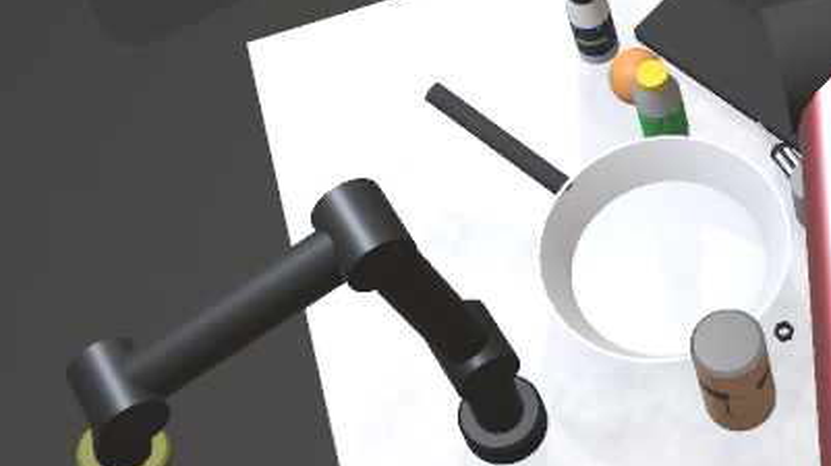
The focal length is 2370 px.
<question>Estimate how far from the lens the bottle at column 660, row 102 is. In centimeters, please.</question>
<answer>225 centimetres</answer>
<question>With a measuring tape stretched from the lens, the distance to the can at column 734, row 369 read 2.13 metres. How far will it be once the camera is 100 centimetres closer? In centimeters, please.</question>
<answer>113 centimetres</answer>
